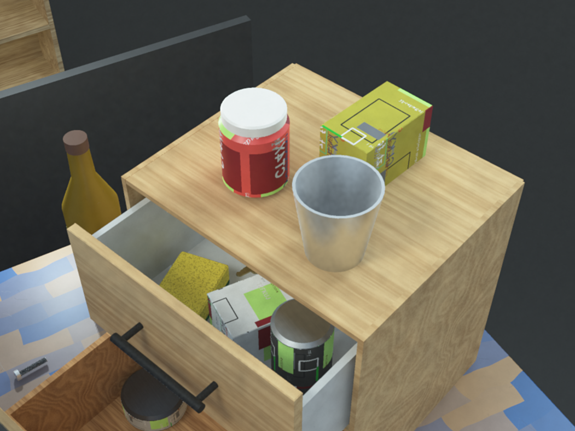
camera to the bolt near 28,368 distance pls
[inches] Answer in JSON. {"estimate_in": 46}
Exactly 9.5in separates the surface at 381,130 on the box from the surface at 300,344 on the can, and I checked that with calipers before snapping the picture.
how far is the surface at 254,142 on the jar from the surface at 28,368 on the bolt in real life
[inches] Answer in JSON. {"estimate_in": 20.7}
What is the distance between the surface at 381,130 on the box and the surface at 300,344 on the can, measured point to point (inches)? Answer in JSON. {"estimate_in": 9.5}
